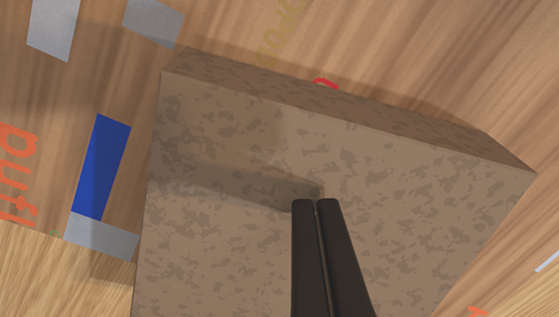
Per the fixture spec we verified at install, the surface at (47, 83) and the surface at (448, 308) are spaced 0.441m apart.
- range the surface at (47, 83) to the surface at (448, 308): 0.441m.
